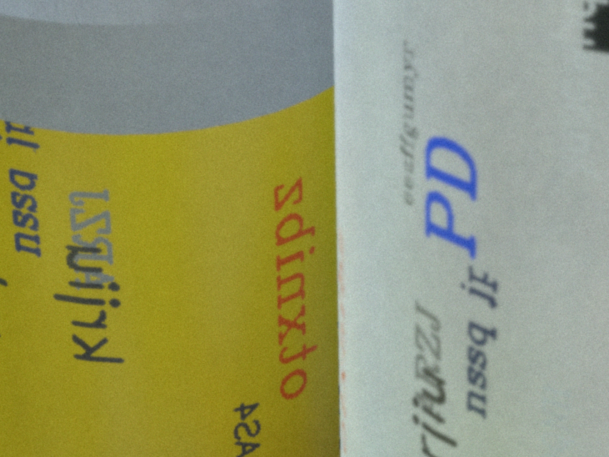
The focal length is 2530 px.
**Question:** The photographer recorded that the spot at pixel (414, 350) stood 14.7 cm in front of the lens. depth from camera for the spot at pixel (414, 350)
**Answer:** That's 14.7 cm.

